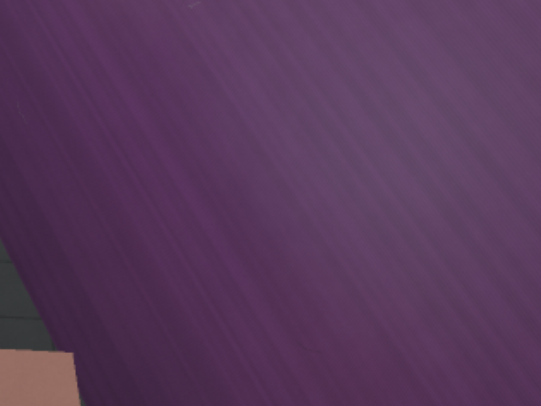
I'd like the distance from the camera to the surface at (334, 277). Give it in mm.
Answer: 204
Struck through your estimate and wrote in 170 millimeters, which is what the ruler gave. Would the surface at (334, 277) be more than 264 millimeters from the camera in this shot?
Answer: No
